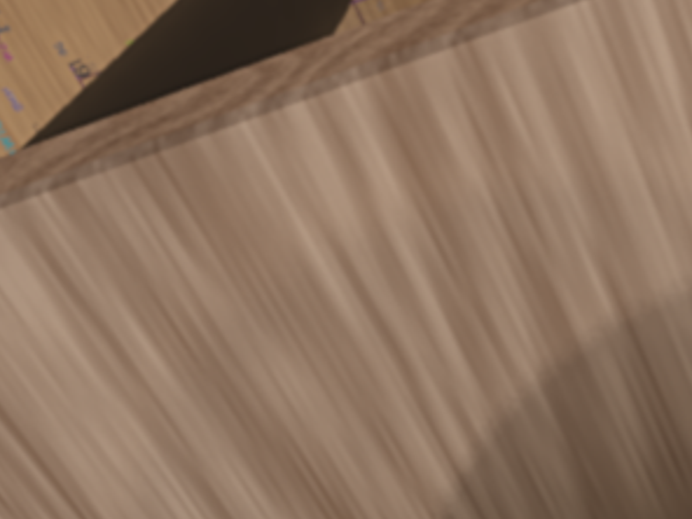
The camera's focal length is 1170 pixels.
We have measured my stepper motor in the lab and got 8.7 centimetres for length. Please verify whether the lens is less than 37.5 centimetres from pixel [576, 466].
Yes
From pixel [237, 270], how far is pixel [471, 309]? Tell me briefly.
Going straight from pixel [237, 270] to pixel [471, 309] covers 4.5 centimetres.
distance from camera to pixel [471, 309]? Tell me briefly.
The range from the camera to pixel [471, 309] is 22.6 centimetres.
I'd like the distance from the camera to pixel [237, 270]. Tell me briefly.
The camera sees pixel [237, 270] at a depth of 23.1 centimetres.
